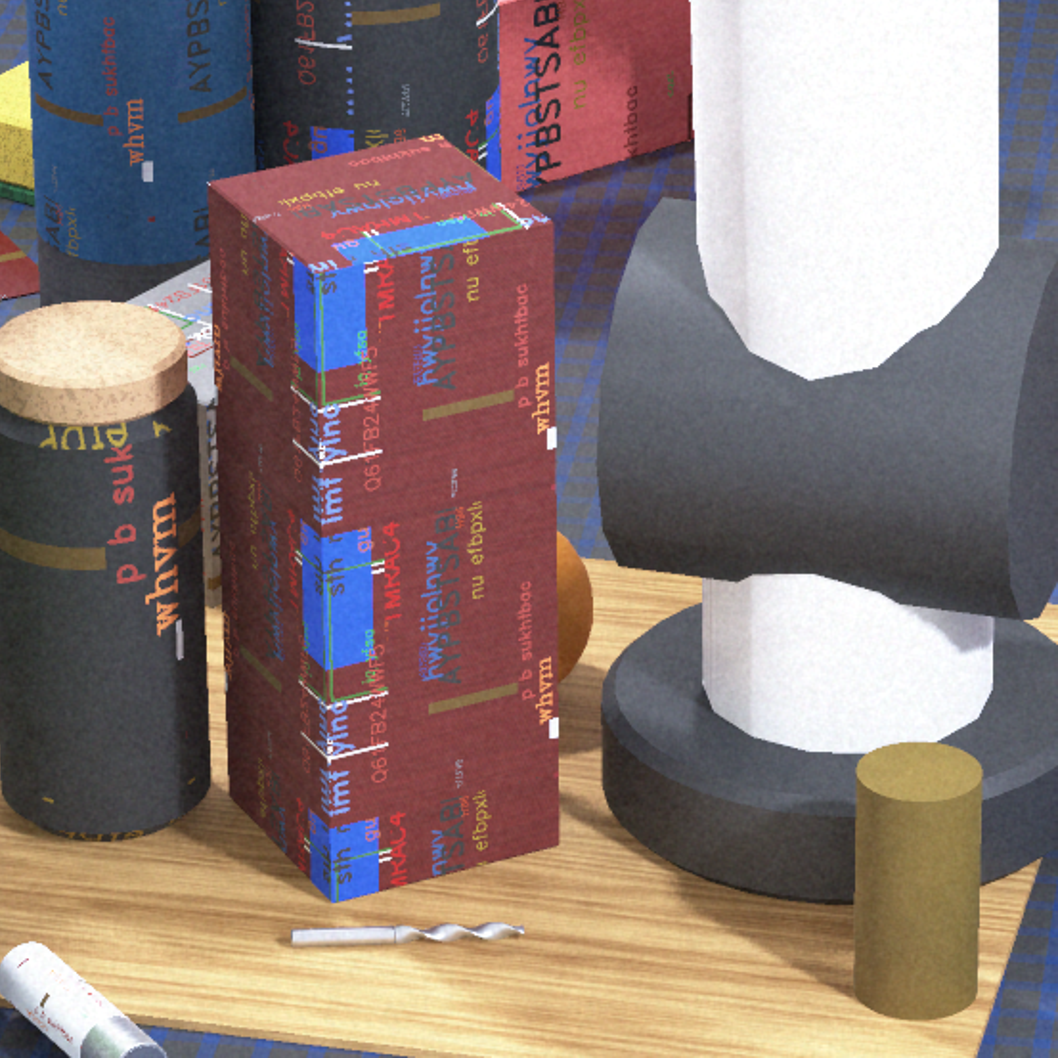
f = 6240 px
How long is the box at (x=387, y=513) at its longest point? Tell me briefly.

Roughly 0.21 metres.

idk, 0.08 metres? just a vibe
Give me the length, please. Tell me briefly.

Probably 0.21 metres.

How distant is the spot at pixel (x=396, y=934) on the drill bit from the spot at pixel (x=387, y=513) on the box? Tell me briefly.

My estimate is 0.12 metres.

